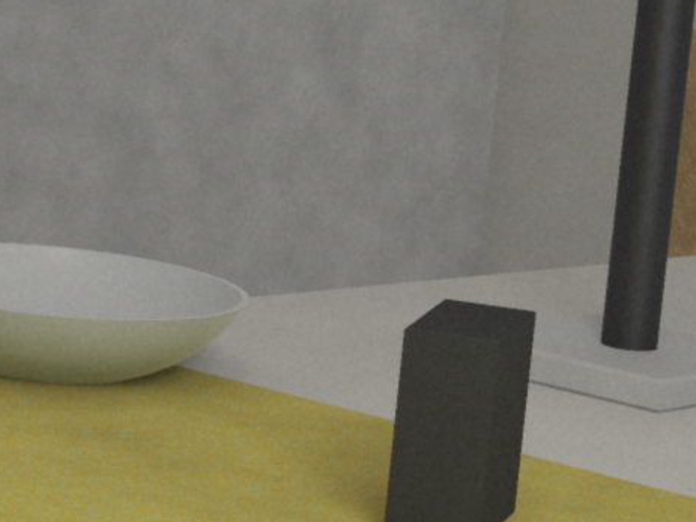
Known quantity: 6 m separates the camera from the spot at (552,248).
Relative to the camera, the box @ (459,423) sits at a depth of 2.4 m.
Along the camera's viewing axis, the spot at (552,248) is 6 m out.
